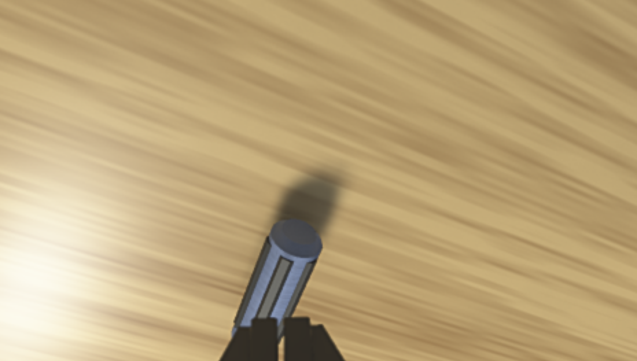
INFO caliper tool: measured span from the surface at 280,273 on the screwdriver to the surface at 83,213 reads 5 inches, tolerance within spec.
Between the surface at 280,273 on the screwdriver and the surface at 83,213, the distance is 5 inches.
